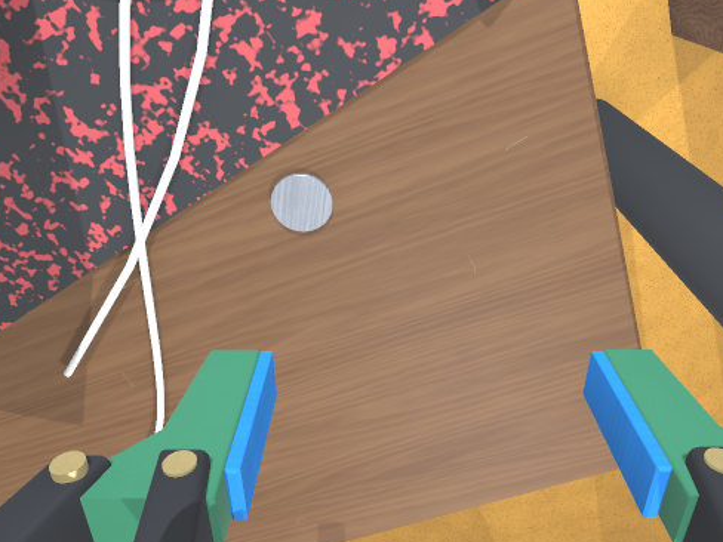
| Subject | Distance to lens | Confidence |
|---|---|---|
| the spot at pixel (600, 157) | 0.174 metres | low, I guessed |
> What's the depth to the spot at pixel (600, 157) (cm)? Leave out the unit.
21.3
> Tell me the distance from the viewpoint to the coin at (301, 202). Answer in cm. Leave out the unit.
22
